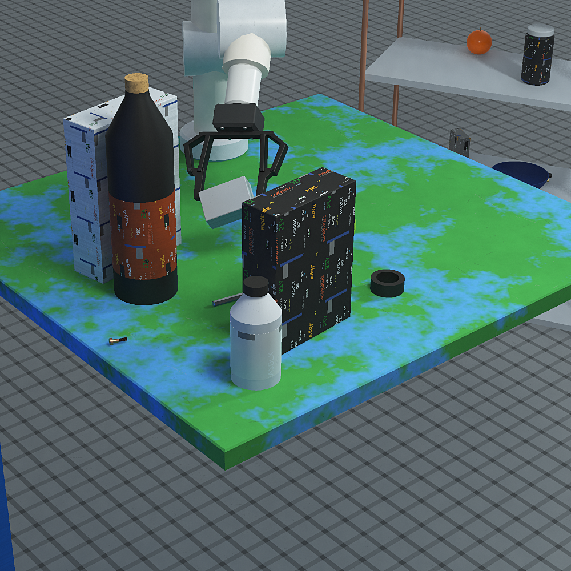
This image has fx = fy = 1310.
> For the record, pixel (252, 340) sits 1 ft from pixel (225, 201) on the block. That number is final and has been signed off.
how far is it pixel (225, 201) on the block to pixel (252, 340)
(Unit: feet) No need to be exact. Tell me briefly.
1 ft
